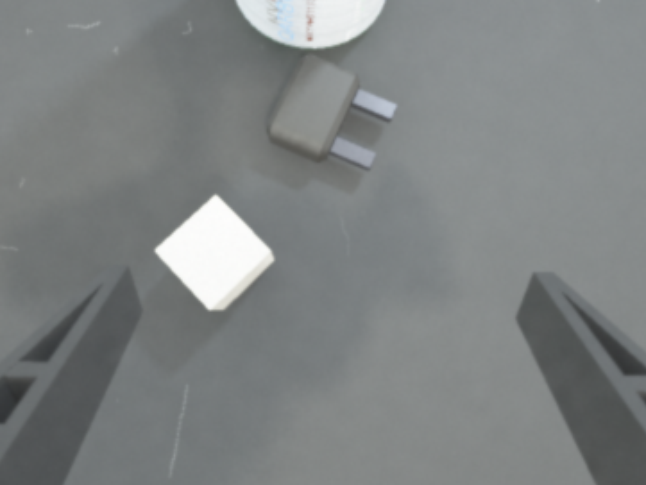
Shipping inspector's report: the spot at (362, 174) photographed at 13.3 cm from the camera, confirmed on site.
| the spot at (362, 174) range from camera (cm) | 13.3 |
